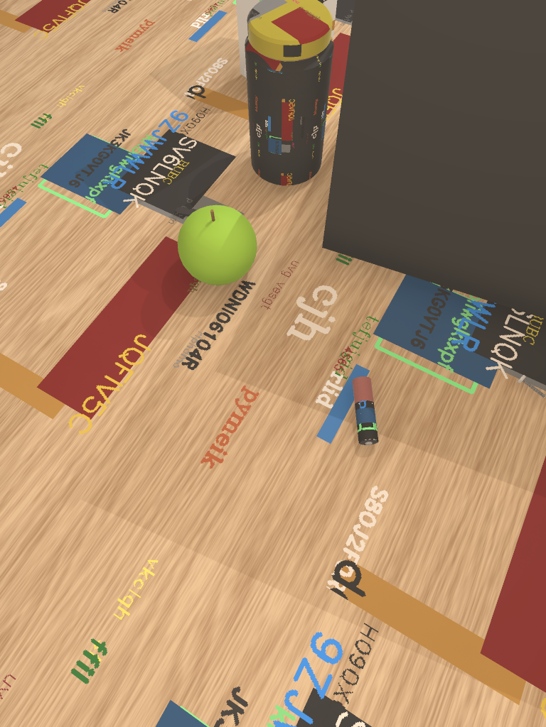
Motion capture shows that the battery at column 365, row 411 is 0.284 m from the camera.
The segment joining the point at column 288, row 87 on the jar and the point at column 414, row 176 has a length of 0.102 m.
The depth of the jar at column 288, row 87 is 0.301 m.
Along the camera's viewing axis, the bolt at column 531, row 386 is 0.299 m out.
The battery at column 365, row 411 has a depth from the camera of 0.284 m.
